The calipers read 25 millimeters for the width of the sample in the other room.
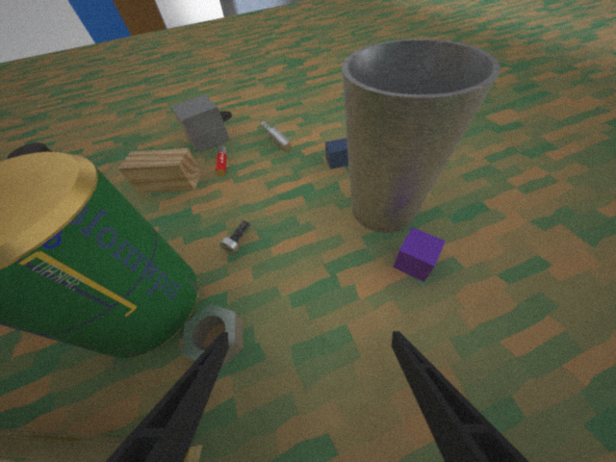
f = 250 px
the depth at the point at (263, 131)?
It's roughly 320 millimeters from the lens.
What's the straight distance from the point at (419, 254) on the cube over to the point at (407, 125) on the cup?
It comes to 84 millimeters.
